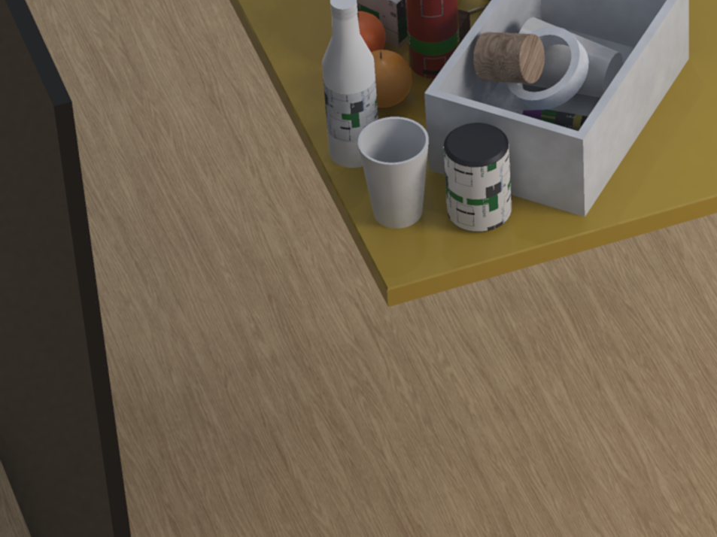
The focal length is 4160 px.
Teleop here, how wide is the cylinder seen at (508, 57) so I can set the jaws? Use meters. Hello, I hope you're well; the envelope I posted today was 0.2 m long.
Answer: 0.06 m
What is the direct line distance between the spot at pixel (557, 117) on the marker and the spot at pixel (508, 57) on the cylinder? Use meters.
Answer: 0.12 m
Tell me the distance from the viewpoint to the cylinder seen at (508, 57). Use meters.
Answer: 4.8 m
